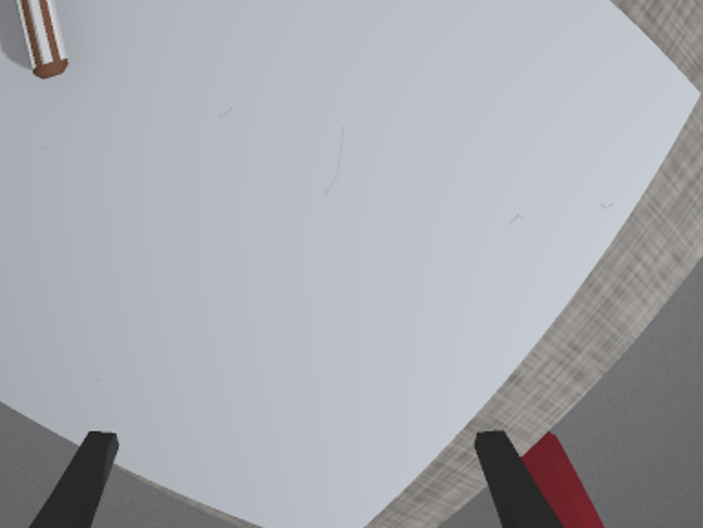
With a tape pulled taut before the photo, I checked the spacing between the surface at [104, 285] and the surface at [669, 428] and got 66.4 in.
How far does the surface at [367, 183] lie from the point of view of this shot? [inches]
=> 7.4 in.
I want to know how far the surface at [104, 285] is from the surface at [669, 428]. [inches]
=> 66.4 in.
